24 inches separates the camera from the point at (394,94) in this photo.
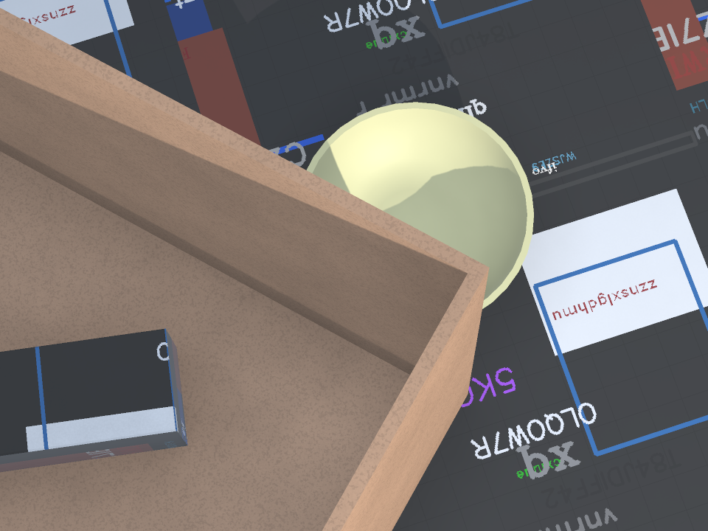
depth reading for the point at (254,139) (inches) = 23.9
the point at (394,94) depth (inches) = 24
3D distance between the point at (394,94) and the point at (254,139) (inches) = 2
